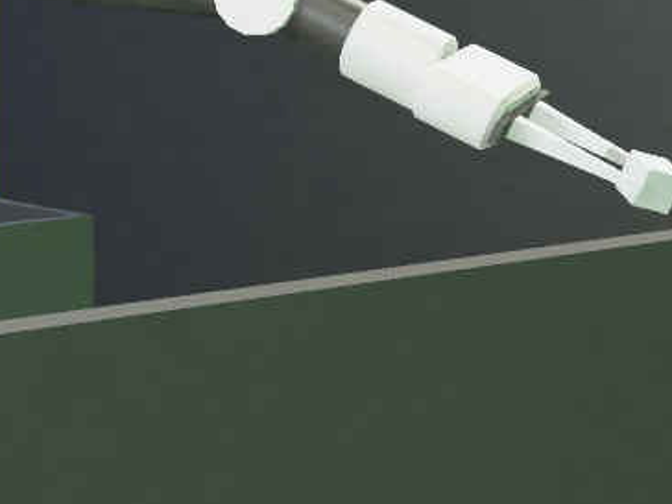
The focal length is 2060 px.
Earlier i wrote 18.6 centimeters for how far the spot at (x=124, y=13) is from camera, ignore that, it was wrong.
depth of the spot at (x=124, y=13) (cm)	499.7
